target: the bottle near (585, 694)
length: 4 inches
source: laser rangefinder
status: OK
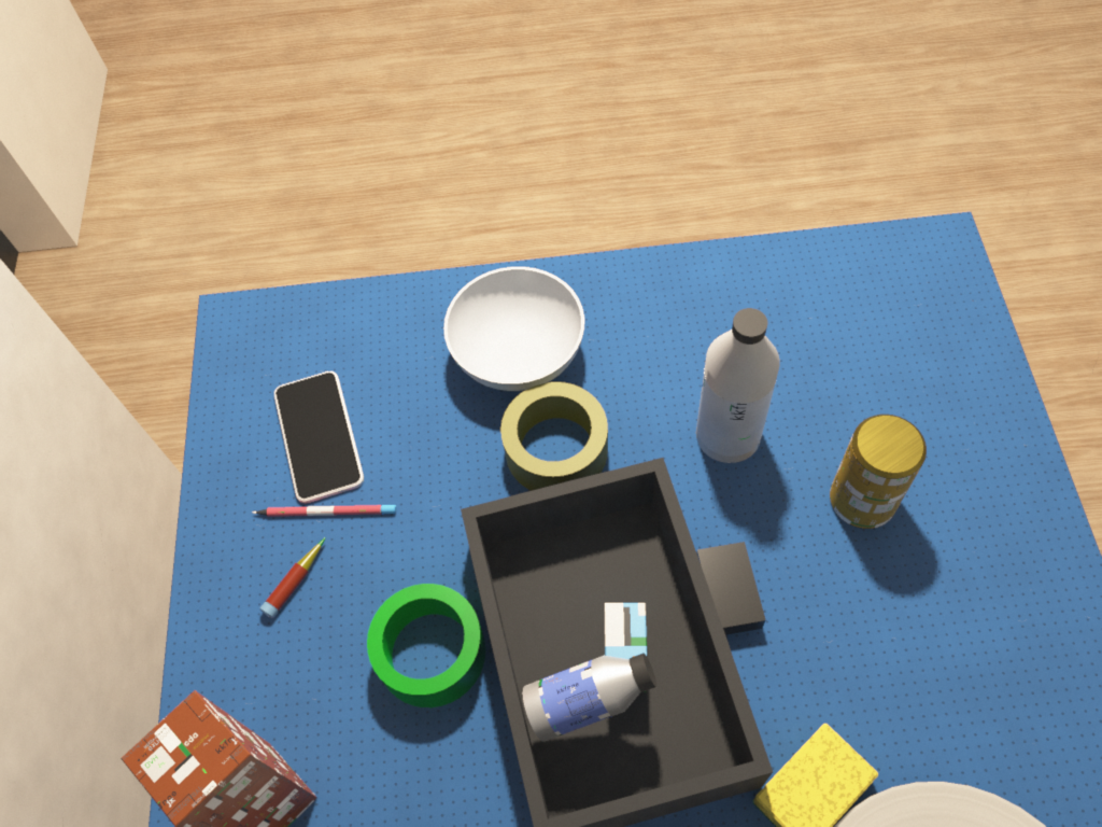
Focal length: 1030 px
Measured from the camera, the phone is 39 inches away.
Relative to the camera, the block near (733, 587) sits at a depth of 35 inches.
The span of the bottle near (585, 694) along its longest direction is 4 inches.
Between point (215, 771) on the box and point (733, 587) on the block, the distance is 17 inches.
